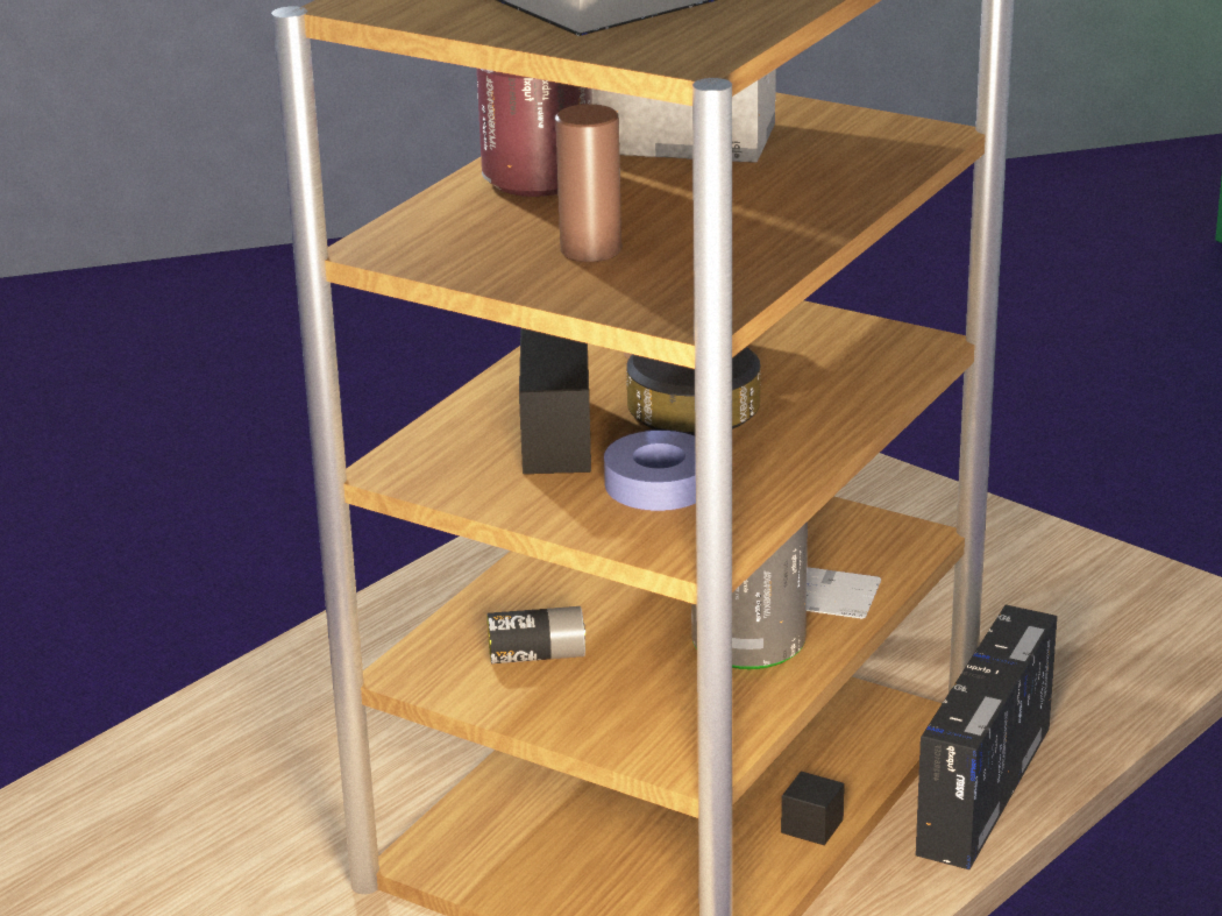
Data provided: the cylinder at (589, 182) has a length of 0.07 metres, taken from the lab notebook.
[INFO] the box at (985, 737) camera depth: 1.27 metres.
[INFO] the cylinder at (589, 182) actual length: 0.07 metres.
